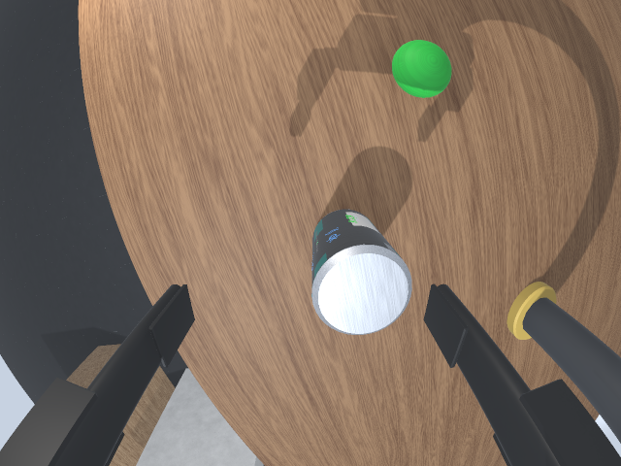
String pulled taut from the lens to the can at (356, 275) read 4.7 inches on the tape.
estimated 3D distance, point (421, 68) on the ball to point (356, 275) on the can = 5 inches.
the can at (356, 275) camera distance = 4.7 inches.
